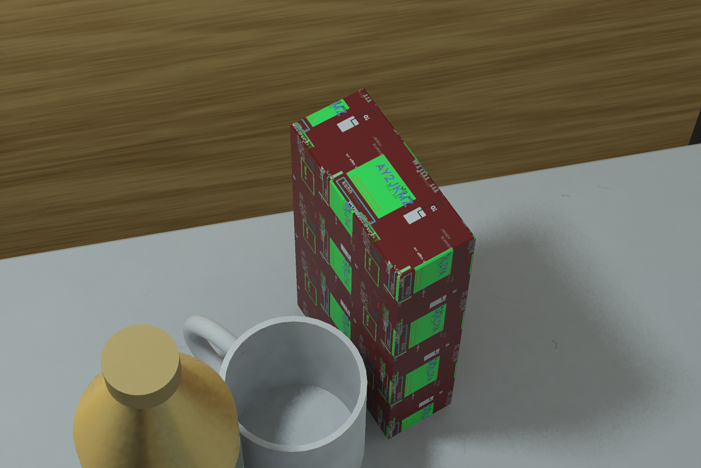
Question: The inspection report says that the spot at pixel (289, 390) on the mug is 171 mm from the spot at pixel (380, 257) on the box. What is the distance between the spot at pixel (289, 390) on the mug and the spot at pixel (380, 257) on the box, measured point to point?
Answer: 171 mm

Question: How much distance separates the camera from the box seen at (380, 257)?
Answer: 696 mm

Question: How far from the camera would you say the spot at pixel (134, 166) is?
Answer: 1147 mm

